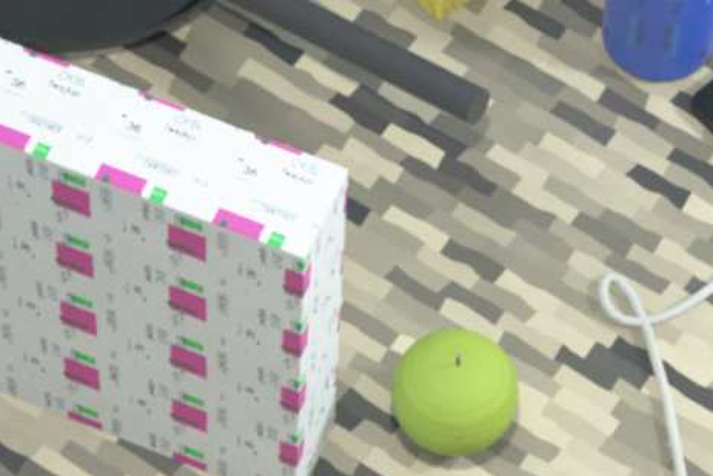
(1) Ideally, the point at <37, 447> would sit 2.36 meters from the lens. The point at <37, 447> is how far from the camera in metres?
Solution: About 2.25 meters.
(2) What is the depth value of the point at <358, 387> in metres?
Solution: About 2.28 meters.
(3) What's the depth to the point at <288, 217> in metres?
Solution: About 2.01 meters.
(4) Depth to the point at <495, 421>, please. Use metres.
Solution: About 2.22 meters.
